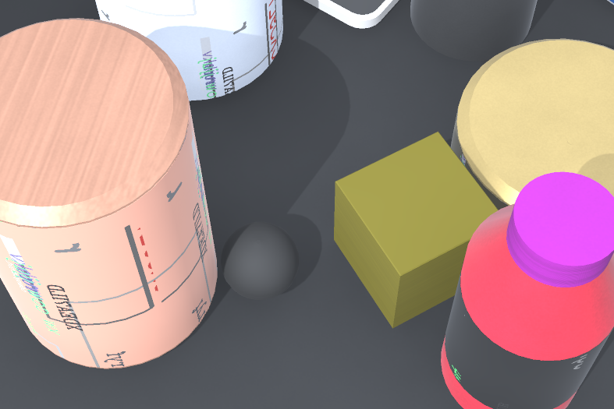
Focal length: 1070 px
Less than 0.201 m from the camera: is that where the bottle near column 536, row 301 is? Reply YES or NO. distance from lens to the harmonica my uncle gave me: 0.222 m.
NO
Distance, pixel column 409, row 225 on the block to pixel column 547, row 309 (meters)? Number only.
0.073
